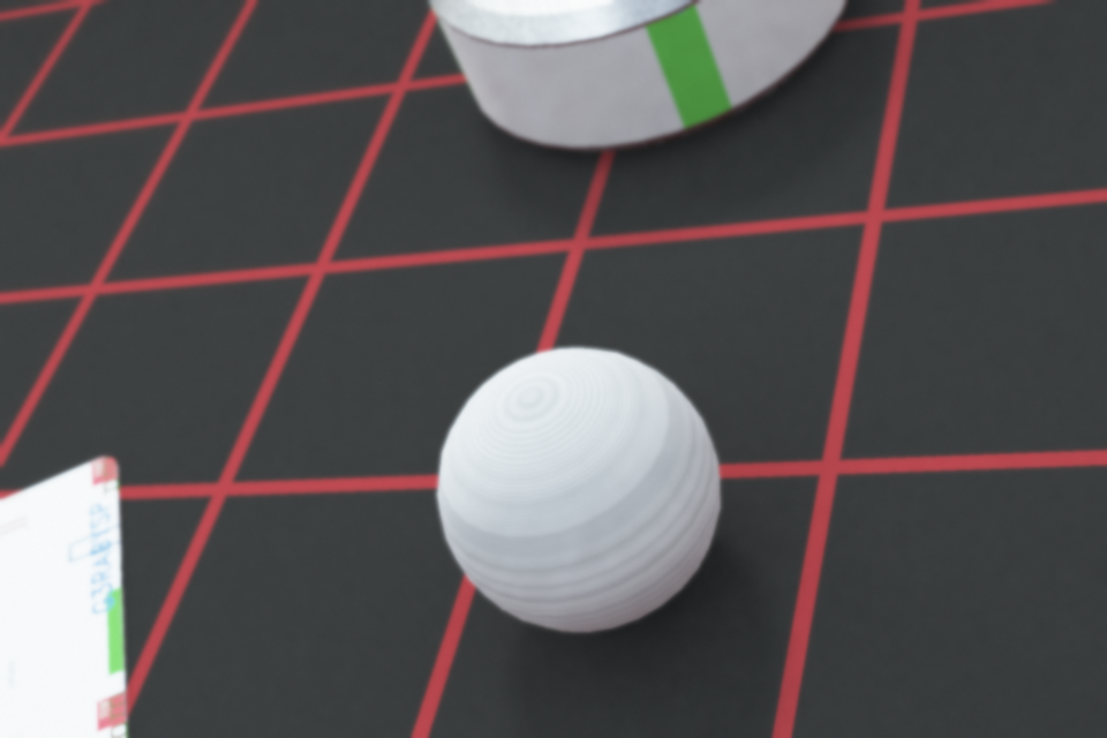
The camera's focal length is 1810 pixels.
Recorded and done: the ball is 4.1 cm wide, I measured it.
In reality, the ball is 4.1 cm wide.
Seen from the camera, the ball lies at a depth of 25.1 cm.
